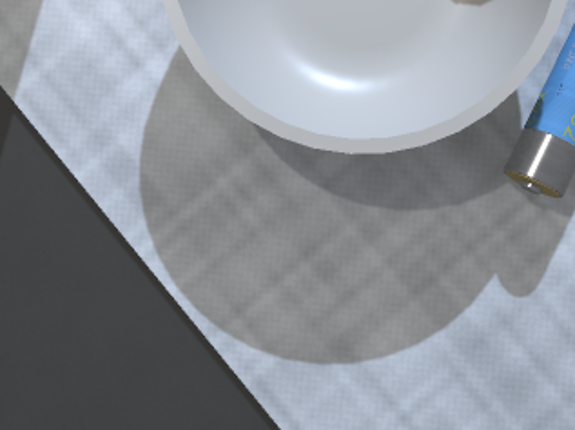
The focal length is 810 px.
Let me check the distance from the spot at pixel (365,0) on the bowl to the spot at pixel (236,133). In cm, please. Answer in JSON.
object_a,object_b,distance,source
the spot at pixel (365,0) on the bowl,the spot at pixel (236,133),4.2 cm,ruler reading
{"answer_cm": 4.2}
